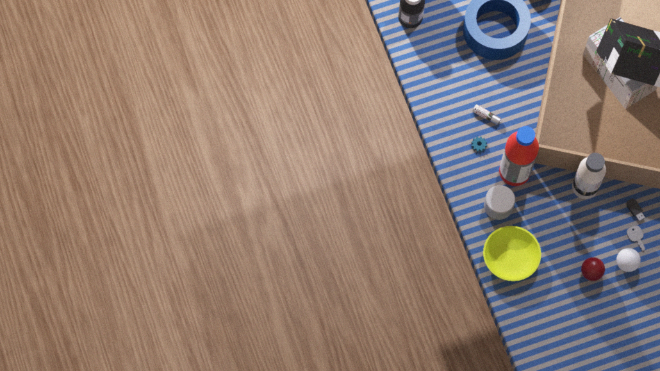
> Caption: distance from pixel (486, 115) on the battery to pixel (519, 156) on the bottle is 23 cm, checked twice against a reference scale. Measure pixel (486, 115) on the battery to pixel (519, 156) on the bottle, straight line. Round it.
23 cm
